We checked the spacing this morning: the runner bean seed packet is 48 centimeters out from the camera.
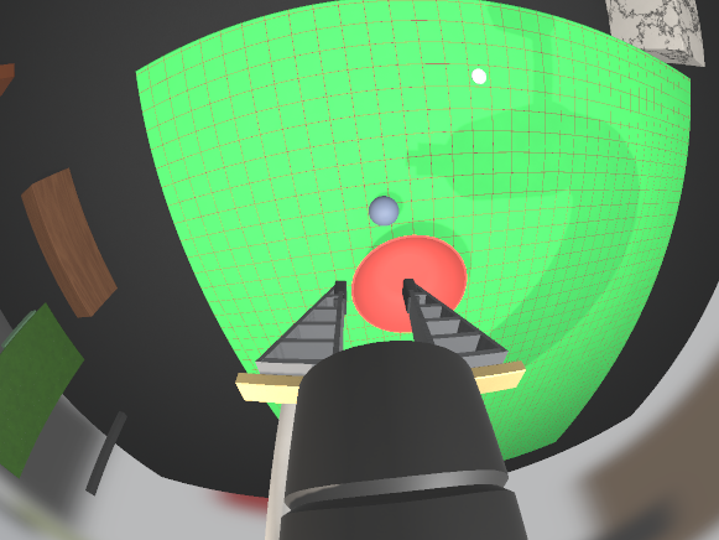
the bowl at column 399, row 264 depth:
40.2 centimeters
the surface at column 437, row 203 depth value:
36 centimeters
